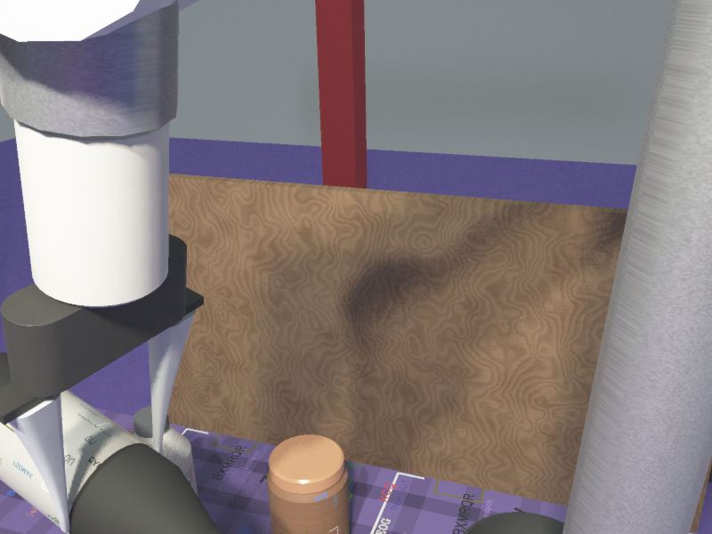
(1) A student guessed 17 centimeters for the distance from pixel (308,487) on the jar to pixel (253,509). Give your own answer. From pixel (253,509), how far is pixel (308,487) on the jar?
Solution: Approximately 13 centimeters.
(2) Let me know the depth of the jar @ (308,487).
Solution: The camera is 58 centimeters from the jar @ (308,487).
